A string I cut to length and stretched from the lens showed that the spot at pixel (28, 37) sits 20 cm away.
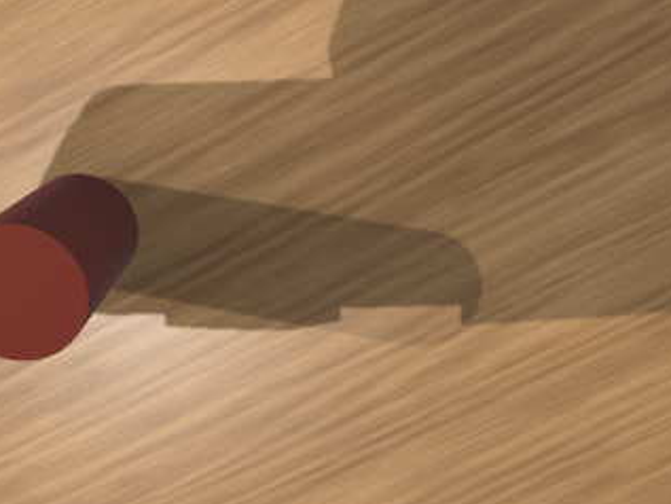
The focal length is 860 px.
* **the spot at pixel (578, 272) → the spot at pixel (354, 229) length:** 5.8 cm
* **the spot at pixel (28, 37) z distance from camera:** 20 cm
